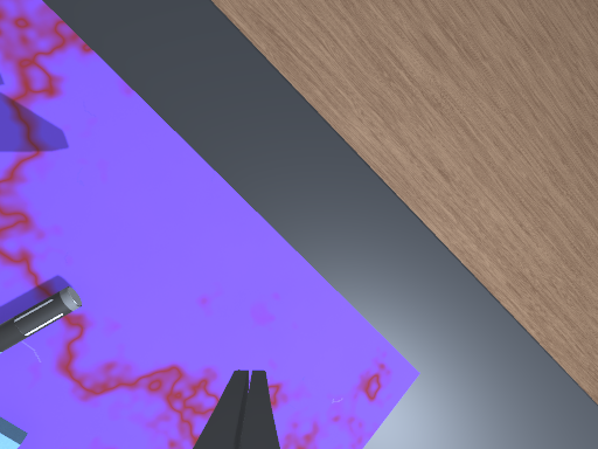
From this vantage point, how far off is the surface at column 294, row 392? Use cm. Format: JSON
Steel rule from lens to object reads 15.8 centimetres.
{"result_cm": 15.8}
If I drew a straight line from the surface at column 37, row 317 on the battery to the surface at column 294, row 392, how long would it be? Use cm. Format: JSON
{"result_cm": 9.8}
